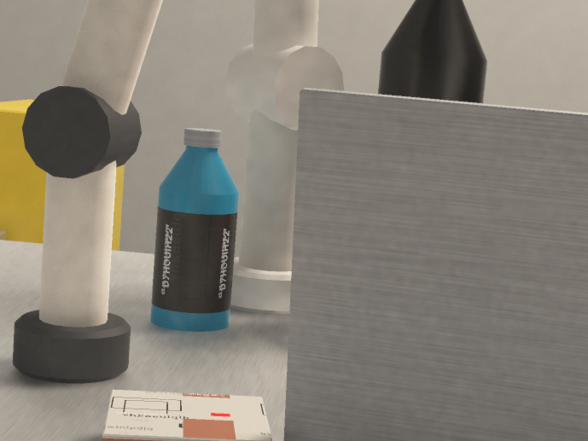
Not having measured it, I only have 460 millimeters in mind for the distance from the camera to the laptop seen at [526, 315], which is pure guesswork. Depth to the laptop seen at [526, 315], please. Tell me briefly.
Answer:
In camera coordinates, the laptop seen at [526, 315] has a depth of 580 millimeters.
